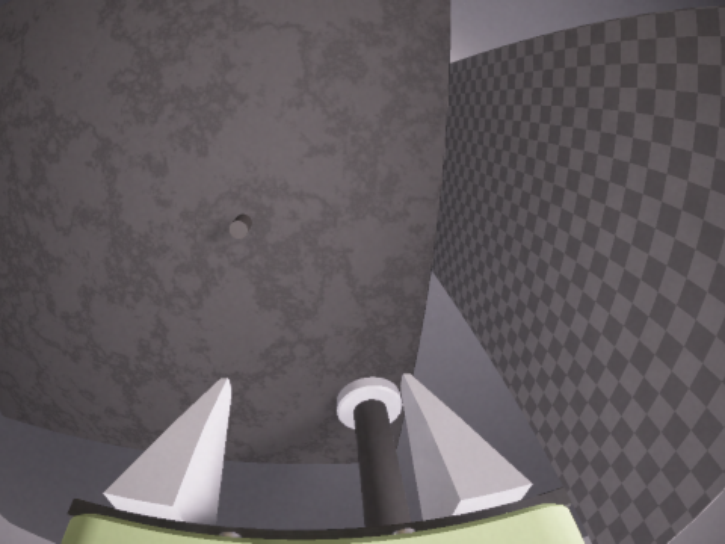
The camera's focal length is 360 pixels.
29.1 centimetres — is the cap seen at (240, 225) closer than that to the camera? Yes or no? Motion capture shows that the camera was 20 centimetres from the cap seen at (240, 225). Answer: Yes.
